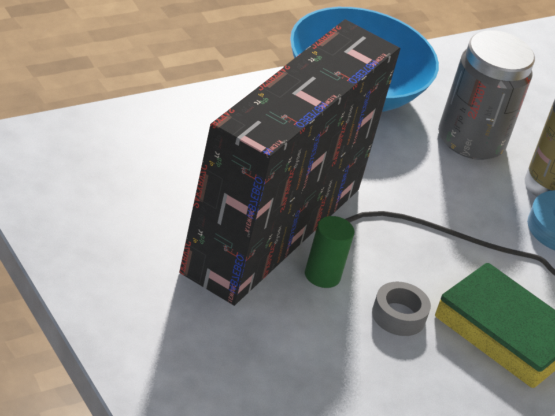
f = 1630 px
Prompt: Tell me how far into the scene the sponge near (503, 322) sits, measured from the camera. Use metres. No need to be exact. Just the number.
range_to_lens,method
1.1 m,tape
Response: 1.1

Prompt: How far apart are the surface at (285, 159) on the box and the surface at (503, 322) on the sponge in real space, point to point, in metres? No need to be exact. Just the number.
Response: 0.2

